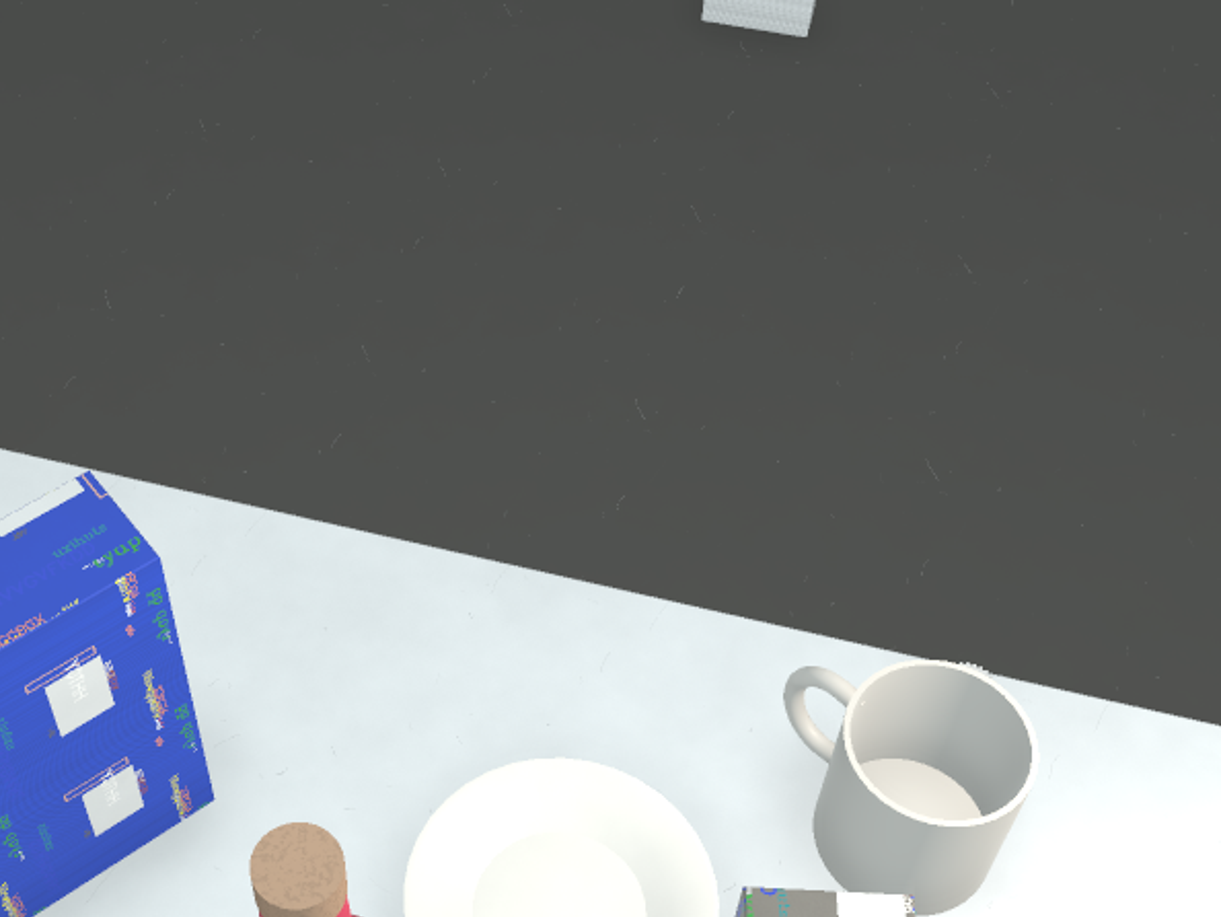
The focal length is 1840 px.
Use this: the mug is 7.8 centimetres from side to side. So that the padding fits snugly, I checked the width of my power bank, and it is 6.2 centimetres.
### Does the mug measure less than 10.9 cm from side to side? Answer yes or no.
Yes

